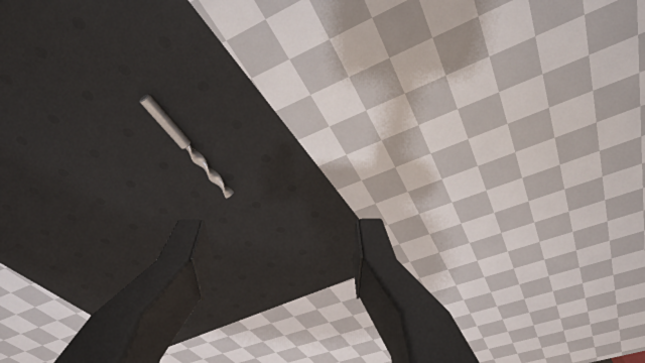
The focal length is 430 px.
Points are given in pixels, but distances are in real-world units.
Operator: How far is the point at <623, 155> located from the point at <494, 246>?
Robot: Around 10.2 cm.
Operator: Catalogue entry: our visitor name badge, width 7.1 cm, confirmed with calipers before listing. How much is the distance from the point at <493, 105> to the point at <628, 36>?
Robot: Around 7 cm.
